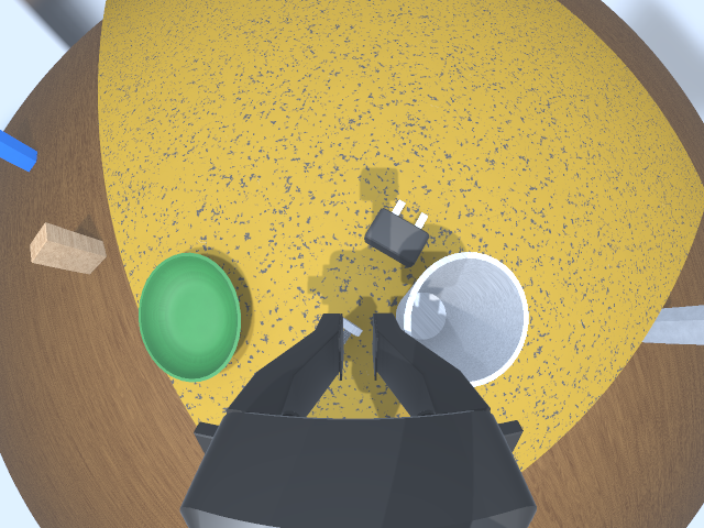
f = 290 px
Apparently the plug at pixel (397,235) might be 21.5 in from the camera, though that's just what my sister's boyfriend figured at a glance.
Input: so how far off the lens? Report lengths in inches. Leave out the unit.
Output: 8.8
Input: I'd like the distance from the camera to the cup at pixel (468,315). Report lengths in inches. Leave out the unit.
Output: 7.5
